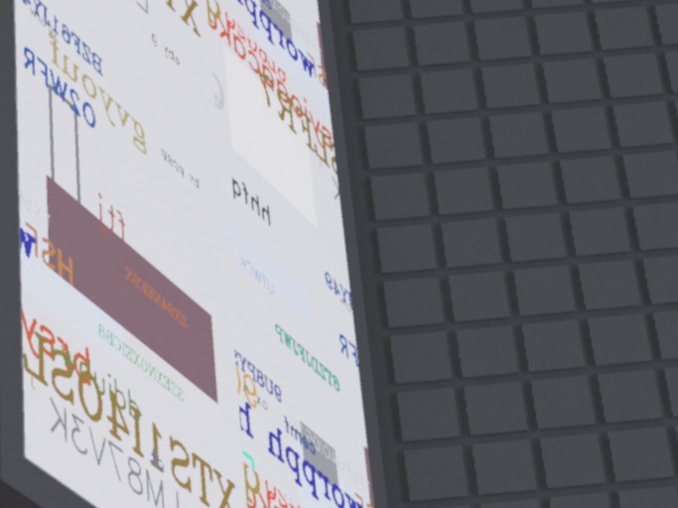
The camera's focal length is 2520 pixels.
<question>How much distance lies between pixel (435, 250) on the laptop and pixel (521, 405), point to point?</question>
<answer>2.3 inches</answer>
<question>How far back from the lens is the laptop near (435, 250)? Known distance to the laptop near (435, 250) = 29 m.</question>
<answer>29 m can't be right. It looks like about 29 inches.</answer>
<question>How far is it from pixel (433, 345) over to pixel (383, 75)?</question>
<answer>4 inches</answer>
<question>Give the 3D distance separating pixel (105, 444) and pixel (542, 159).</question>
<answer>9.5 inches</answer>
